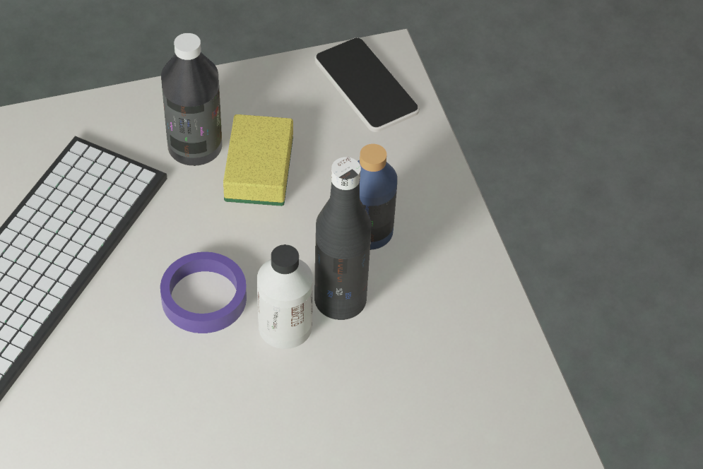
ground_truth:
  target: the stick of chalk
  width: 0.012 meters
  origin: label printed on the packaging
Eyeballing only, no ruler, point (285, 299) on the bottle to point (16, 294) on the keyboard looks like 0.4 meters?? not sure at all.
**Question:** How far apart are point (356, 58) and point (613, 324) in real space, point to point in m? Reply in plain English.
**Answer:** Around 0.85 meters, point to point.

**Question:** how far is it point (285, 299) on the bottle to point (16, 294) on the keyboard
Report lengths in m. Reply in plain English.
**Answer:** Approximately 0.32 meters.

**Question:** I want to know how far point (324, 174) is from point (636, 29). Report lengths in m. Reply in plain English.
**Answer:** ~1.36 meters

